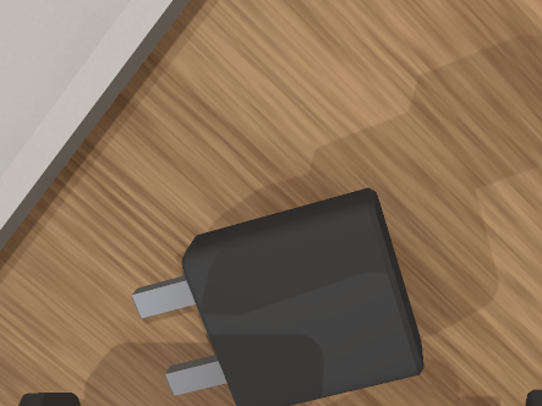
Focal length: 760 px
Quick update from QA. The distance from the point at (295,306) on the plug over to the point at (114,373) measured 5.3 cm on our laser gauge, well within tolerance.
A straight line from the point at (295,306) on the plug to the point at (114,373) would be 5.3 cm long.
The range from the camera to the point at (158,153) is 15.9 cm.
